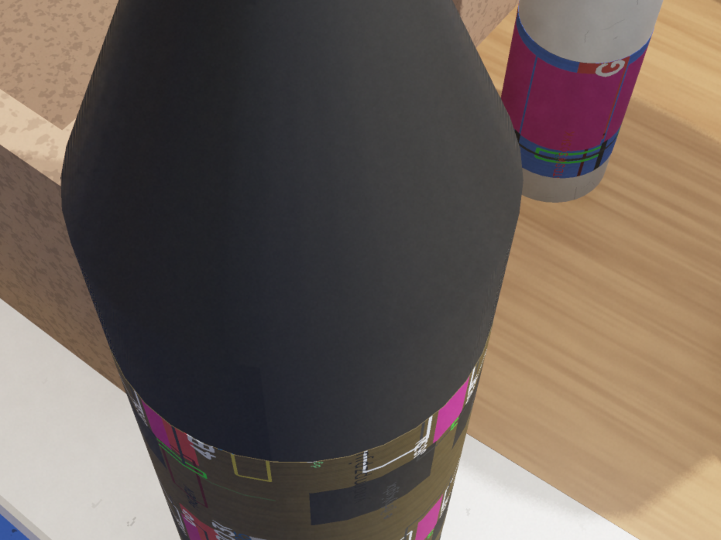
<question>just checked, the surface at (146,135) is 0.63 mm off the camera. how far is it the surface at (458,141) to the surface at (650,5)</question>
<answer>Roughly 203 mm in a straight line.</answer>
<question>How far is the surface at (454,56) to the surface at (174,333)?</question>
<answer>57 mm</answer>
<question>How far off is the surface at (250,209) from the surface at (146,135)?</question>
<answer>Approximately 17 mm.</answer>
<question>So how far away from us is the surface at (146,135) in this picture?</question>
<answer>0.63 mm can't be right. It looks like about 147 mm.</answer>
